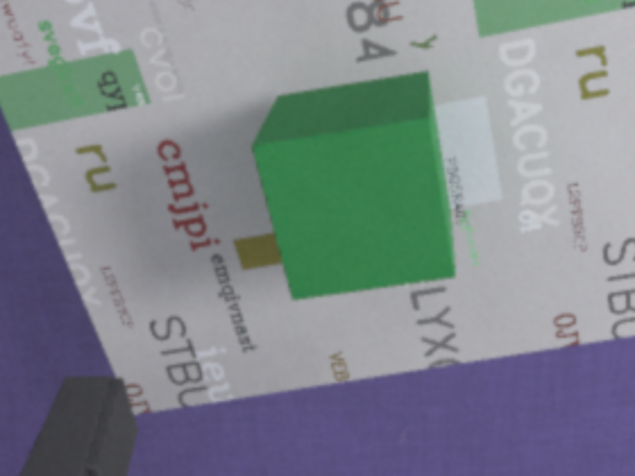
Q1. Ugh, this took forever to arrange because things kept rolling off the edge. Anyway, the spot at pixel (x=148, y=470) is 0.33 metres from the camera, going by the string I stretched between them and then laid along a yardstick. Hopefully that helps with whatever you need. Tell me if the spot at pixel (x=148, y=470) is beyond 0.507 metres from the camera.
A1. No

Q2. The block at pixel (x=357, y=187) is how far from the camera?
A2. Approximately 0.188 metres

